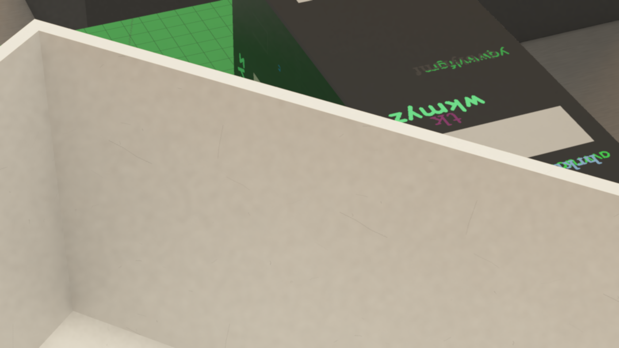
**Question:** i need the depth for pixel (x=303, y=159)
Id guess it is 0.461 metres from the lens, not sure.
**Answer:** 0.422 metres

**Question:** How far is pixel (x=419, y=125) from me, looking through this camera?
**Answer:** 0.489 metres

